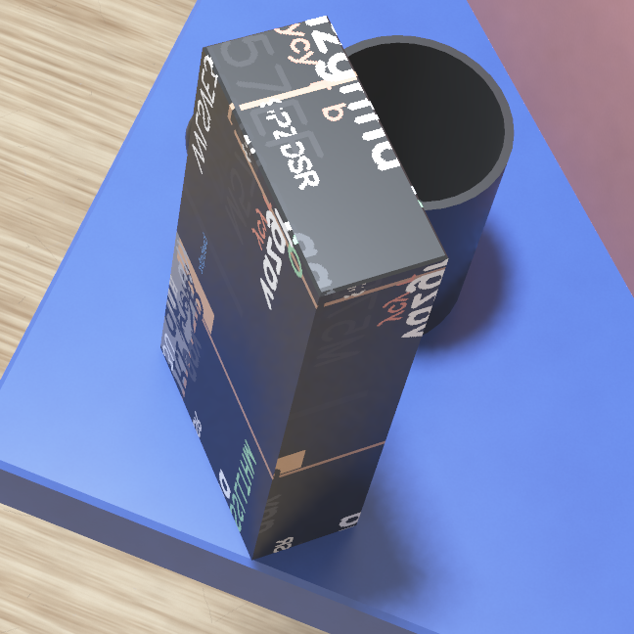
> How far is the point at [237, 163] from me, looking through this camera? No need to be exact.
0.61 meters.
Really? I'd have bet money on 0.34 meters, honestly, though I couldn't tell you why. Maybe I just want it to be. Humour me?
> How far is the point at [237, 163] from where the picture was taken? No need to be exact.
0.61 meters.
